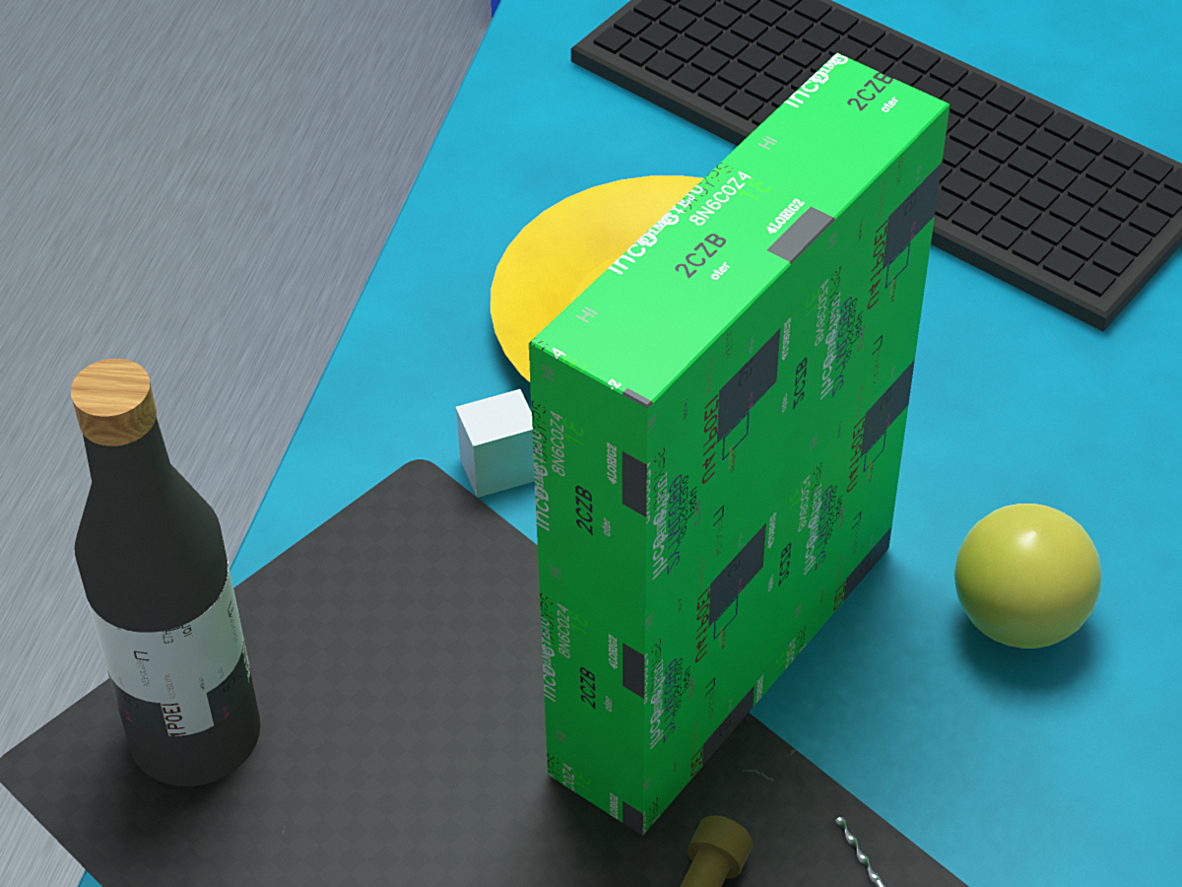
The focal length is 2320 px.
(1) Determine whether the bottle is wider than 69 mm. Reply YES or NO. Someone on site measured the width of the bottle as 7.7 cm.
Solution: YES.
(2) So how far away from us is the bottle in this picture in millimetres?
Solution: 1239
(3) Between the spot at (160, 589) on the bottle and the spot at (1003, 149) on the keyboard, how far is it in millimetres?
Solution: 768
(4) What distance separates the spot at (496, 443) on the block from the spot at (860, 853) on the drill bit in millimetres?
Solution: 354
